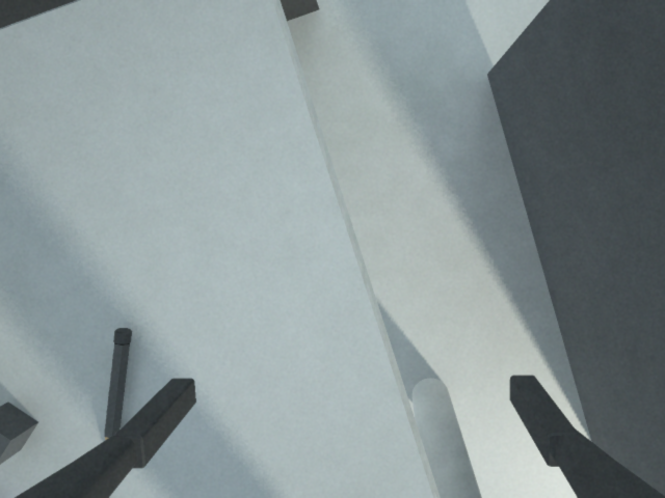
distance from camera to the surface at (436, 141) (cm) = 109.5
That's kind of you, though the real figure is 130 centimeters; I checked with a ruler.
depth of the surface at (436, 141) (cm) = 130
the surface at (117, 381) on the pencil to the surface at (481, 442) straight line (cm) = 124.2
